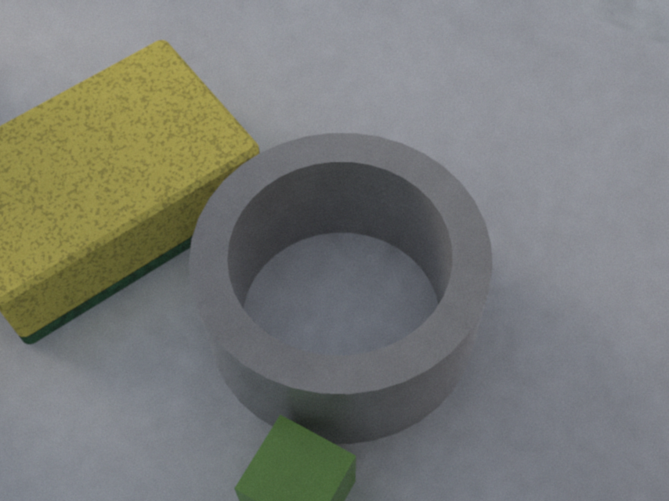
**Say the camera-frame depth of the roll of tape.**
0.342 m

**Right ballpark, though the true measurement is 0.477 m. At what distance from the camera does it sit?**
0.477 m

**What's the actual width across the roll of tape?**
0.14 m

